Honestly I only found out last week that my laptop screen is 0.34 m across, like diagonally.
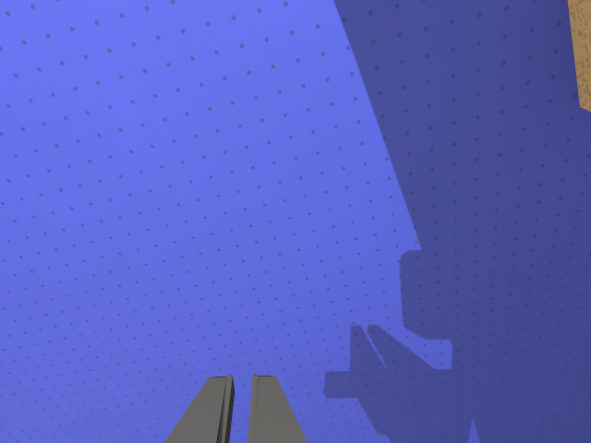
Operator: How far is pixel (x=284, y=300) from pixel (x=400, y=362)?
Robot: Roughly 0.115 m.
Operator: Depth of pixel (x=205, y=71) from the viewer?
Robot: Roughly 0.196 m.
